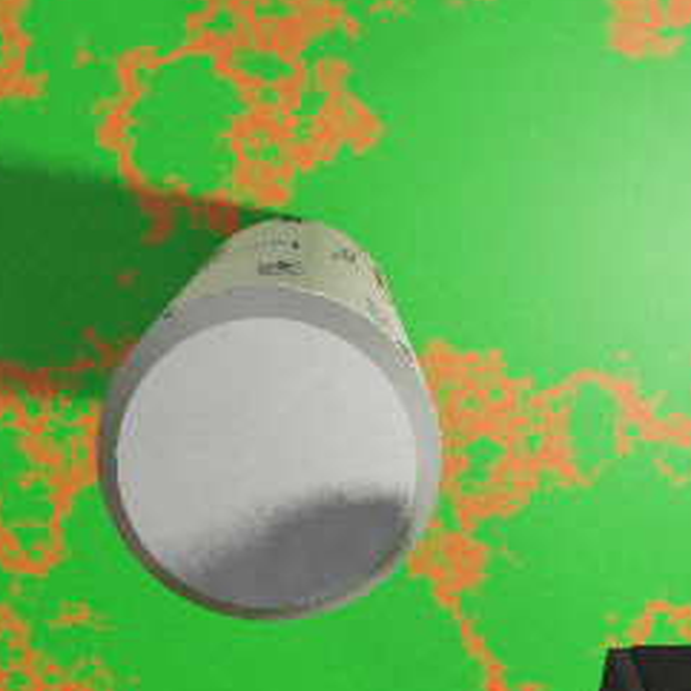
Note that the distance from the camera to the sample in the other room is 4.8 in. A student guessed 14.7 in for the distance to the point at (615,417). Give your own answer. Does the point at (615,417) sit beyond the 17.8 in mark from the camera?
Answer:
Nope.
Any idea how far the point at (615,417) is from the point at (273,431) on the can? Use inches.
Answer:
6.4
